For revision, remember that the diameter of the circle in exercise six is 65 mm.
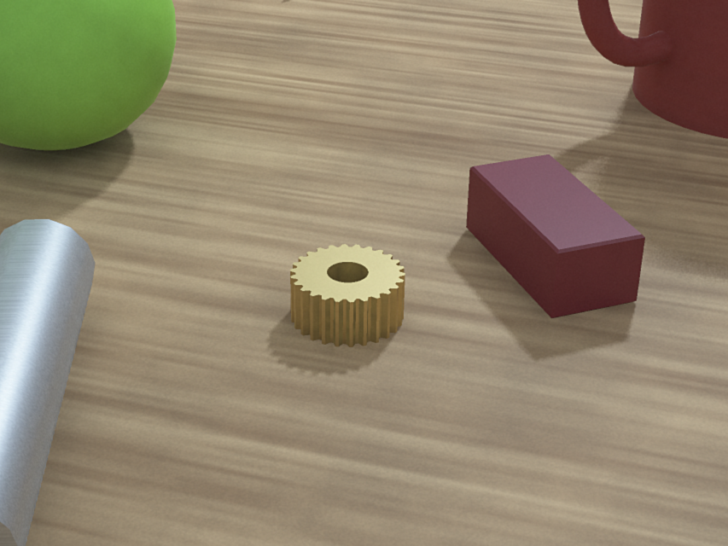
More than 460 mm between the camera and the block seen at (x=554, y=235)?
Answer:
No.
